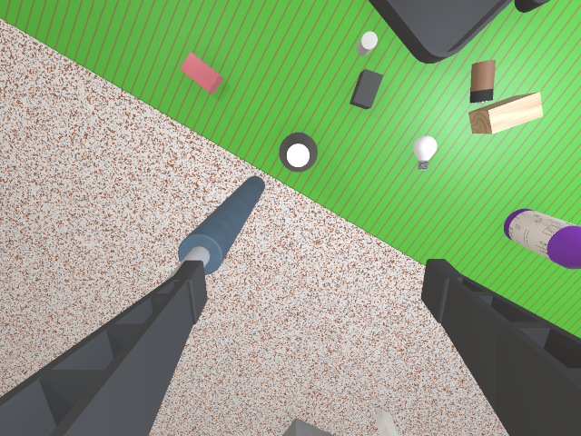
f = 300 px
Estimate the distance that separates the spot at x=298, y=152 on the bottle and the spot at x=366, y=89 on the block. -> roughly 189 mm
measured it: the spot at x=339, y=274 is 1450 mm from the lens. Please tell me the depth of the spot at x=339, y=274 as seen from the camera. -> 1450 mm
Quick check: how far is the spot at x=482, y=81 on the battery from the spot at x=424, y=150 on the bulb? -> roughly 136 mm
